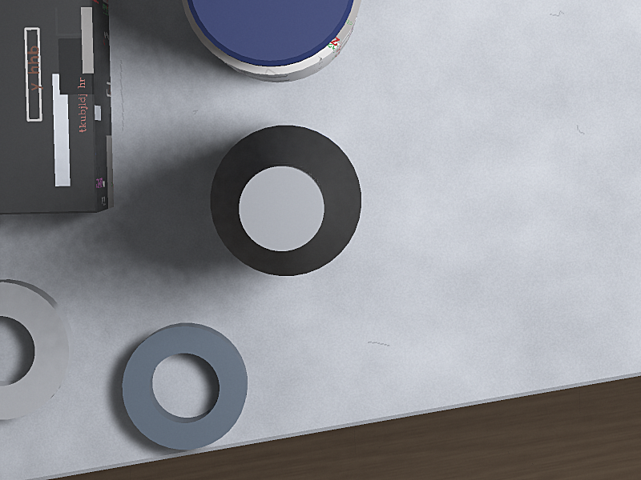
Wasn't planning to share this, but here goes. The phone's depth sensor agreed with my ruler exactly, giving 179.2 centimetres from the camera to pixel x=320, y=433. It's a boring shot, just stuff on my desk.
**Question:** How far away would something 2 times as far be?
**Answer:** 358.4 centimetres

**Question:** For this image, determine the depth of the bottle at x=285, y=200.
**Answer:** 74.8 centimetres

